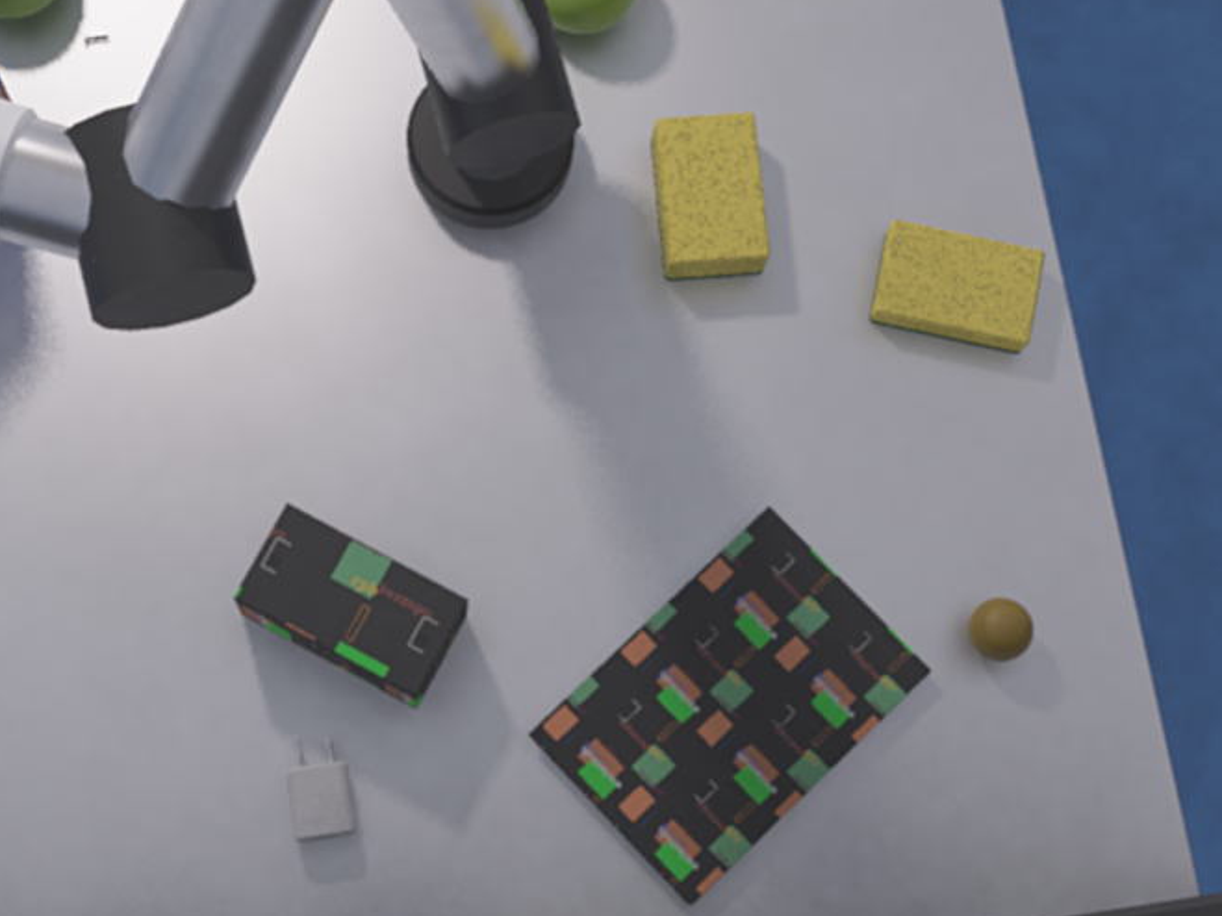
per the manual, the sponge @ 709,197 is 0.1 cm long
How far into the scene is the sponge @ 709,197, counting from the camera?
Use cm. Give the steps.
0.1 cm can't be right, so I'll go by the picture.
Actual size ~ 10.5 cm
Opposite edges: (702, 116), (718, 276)
Size in pixels = sqrt((718 - 702)**2 + (276 - 116)**2) = 161 px
Focal length ~ 2410 px
Distance from the camera = focal length * actual size / size in pixels = 2410 * 10.5 / 161 = 157.2 cm
